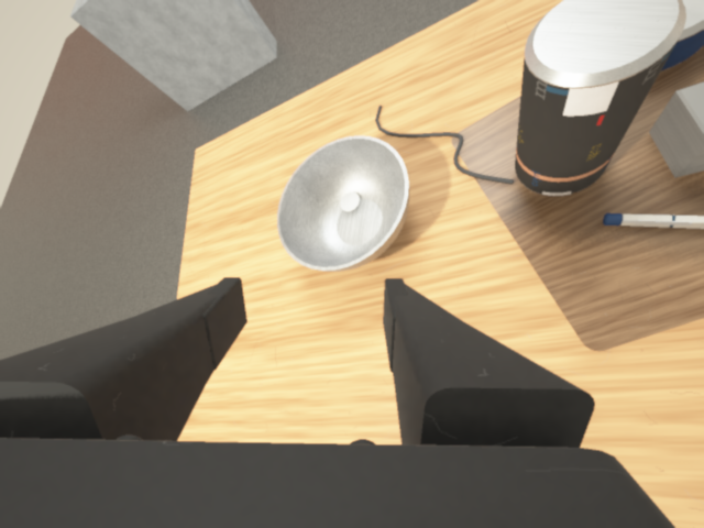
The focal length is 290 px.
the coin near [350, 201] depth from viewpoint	32.9 cm.
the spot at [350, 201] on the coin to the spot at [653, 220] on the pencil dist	25 cm.
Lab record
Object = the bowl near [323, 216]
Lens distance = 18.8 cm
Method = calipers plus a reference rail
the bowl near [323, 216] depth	18.8 cm.
